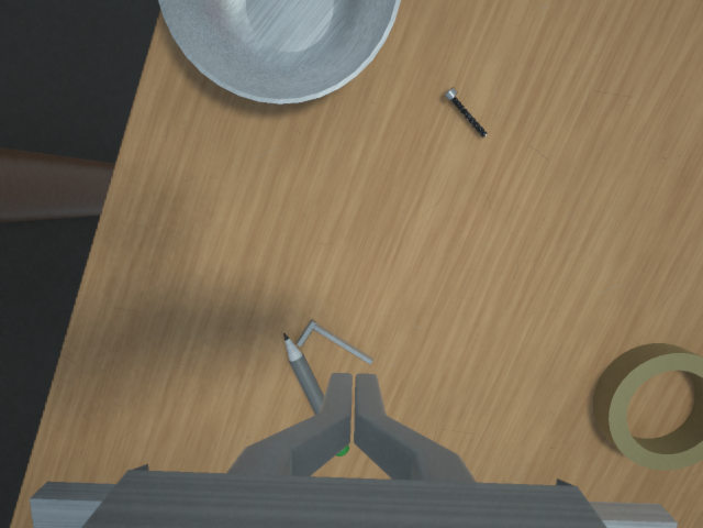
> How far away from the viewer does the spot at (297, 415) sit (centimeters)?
38.2 centimetres
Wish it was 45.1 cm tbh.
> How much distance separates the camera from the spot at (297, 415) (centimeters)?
38.2 centimetres
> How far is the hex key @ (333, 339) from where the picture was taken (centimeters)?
36.4 centimetres
